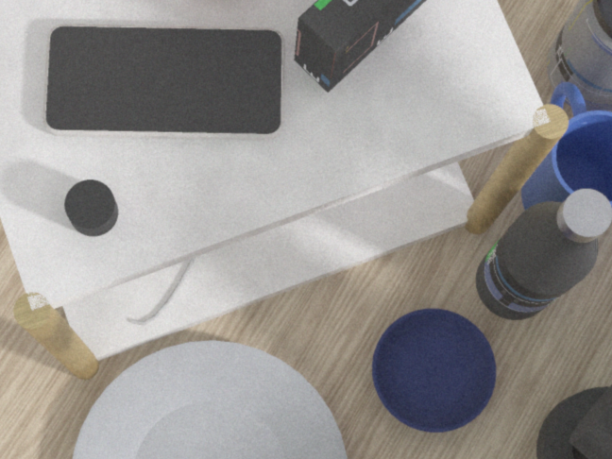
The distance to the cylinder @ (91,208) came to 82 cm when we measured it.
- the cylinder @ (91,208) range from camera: 82 cm
